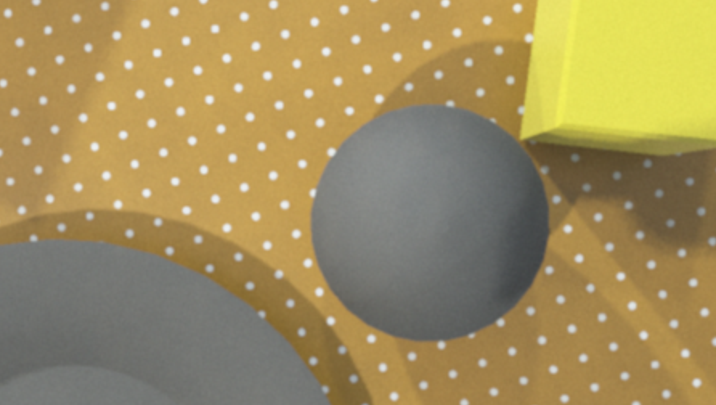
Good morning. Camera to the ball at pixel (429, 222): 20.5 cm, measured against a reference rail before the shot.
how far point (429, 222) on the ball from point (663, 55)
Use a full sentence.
Measured point to point, point (429, 222) on the ball and point (663, 55) are 6.6 cm apart.
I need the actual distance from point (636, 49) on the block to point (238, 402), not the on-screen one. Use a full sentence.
A string stretched from point (636, 49) on the block to point (238, 402) would measure 13 cm.
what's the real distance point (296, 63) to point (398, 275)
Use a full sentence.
The direct distance between point (296, 63) and point (398, 275) works out to 7.9 cm.
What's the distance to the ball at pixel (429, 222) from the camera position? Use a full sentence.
Along the camera's viewing axis, the ball at pixel (429, 222) is 20.5 cm out.
